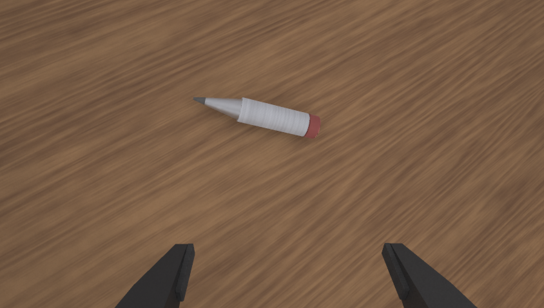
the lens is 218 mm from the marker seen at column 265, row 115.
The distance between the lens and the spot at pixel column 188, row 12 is 233 mm.
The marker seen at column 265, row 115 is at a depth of 218 mm.
